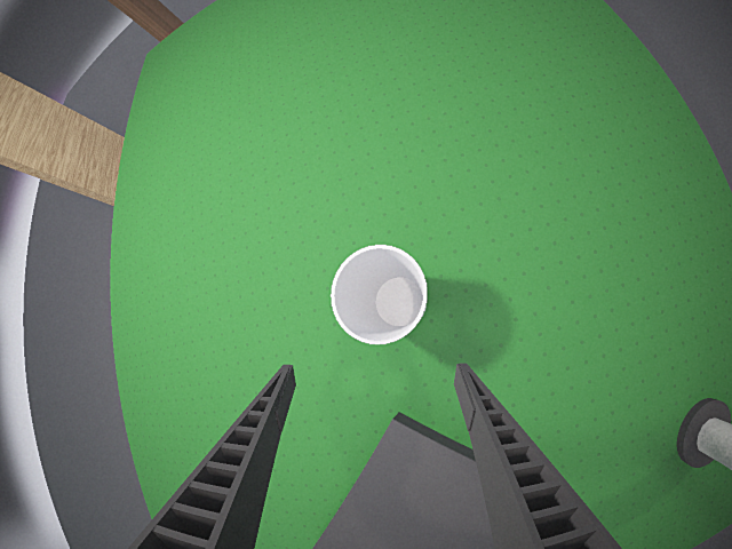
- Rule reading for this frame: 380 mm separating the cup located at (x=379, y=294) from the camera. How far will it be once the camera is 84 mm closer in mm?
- 296 mm
